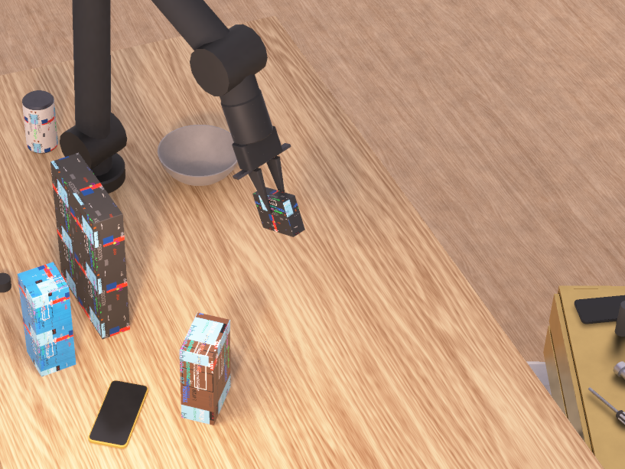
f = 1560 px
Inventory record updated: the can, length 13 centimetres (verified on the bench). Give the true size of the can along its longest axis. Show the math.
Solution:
Physical size ≈ 13.0 cm (your figure)
So the length is 13.0 cm.
